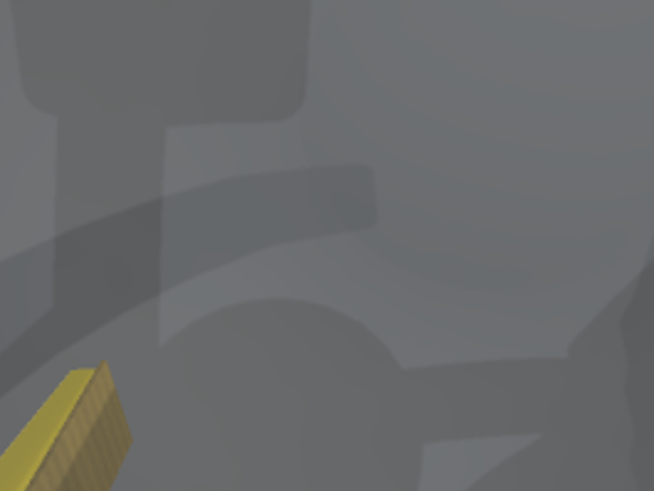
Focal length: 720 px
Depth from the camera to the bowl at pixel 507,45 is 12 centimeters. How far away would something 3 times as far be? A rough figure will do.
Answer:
36 centimeters
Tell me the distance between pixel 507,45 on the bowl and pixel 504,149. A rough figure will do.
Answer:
2 centimeters
